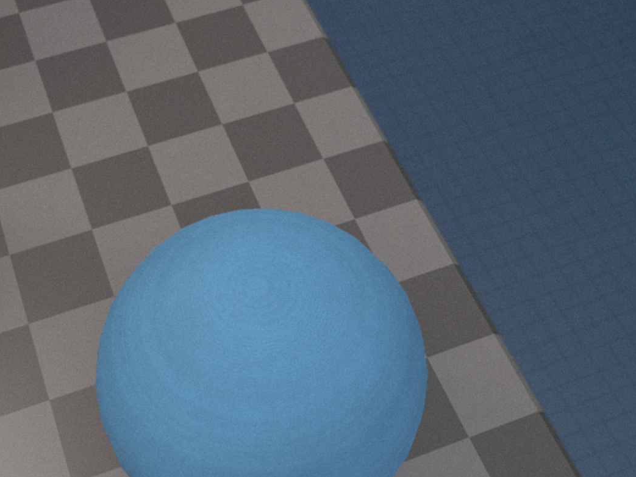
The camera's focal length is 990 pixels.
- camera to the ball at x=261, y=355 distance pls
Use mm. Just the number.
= 168
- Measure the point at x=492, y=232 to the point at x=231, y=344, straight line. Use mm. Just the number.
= 911
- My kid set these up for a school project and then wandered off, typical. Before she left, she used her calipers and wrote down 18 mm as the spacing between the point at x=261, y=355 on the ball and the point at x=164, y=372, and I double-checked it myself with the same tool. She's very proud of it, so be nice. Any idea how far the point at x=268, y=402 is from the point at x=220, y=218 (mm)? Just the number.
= 42
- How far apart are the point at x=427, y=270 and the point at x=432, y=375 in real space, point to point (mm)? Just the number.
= 30
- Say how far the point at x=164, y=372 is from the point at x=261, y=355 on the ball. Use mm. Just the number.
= 18
